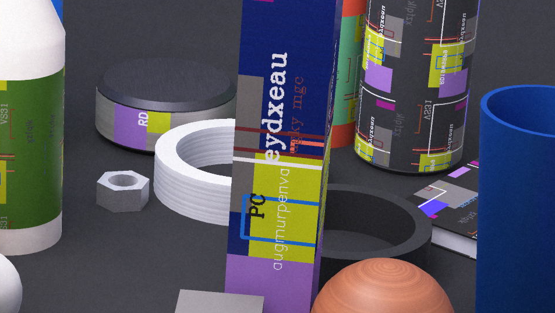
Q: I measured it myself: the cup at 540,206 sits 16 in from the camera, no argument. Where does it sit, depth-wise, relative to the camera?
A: 16 in
